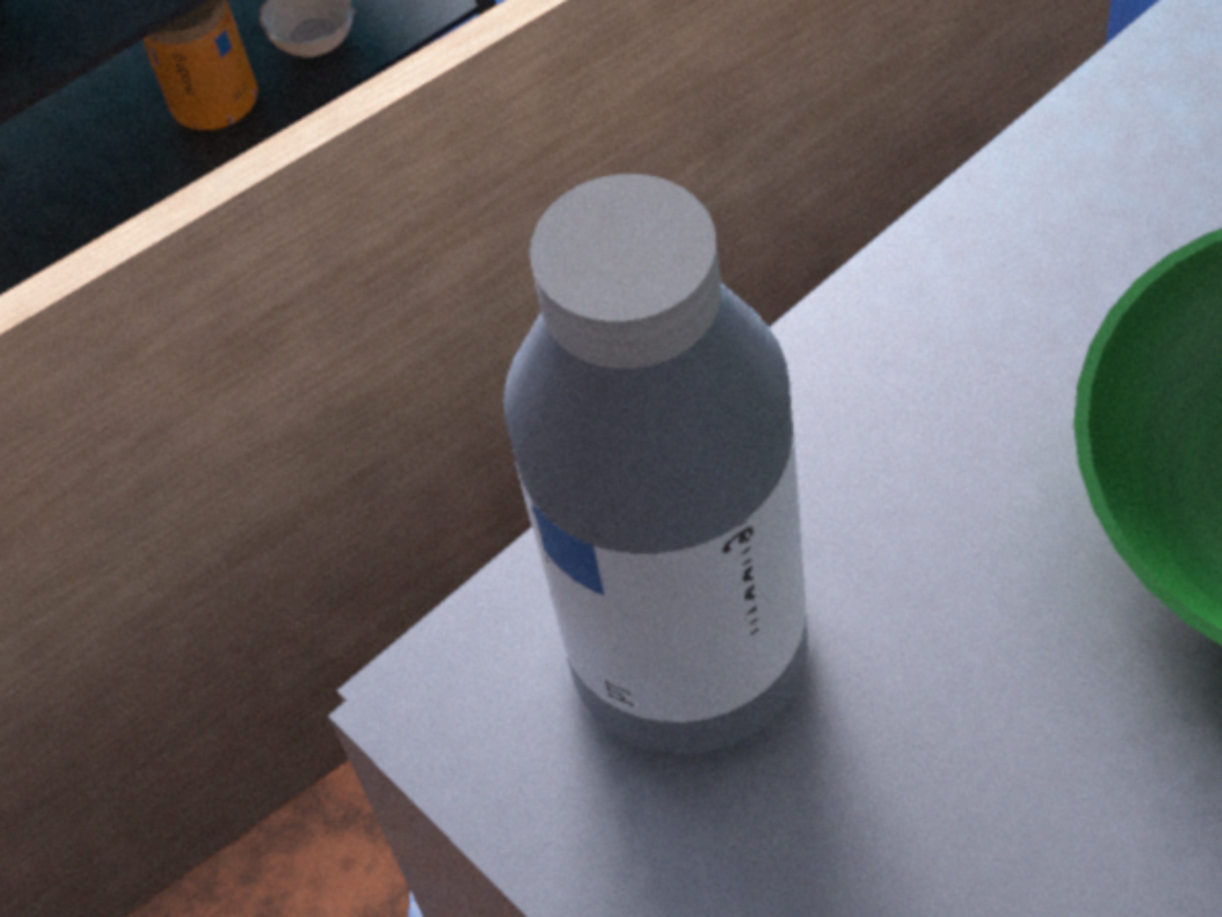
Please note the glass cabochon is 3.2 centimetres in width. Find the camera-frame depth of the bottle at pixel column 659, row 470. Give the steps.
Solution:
Actual span ≈ 4.8 cm
Opposite edges: (525, 495), (792, 431)
Apparent span = √((792 - 525)² + (495 - 431)²) = 275 px
Focal length ≈ 2230 px
Distance = focal length · actual span / apparent span = 2230 · 4.8 / 275 = 38.9 cm
